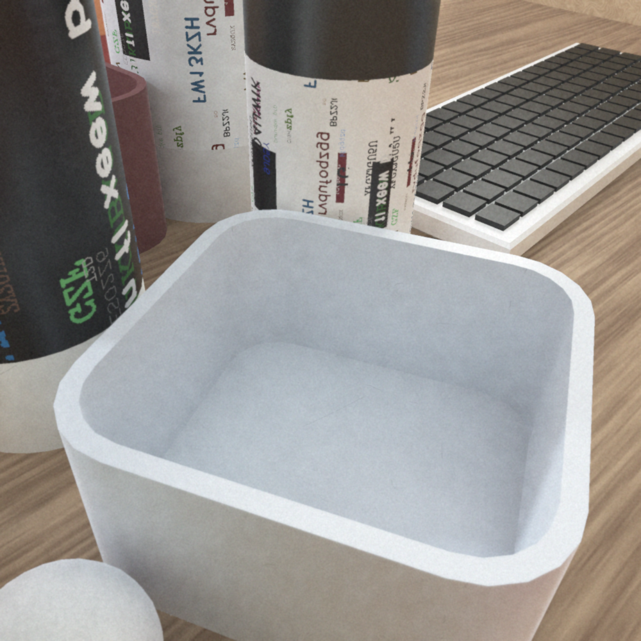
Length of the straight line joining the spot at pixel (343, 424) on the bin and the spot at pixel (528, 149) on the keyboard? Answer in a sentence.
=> Taking depth into account, the spot at pixel (343, 424) on the bin and the spot at pixel (528, 149) on the keyboard are 23.8 cm apart.
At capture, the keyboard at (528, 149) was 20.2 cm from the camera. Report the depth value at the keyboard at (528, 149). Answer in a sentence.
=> The camera depth at the keyboard at (528, 149) is 20.2 cm.
